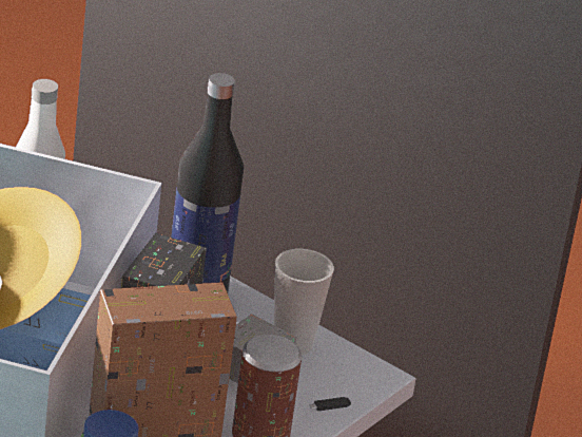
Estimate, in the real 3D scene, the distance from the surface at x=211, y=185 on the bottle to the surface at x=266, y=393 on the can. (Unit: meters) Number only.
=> 0.29
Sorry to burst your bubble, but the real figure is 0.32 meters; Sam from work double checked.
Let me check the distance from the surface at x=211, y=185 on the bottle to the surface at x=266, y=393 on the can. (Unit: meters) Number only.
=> 0.32
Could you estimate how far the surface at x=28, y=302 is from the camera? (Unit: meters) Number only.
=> 3.17
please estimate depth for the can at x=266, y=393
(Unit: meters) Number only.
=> 3.13
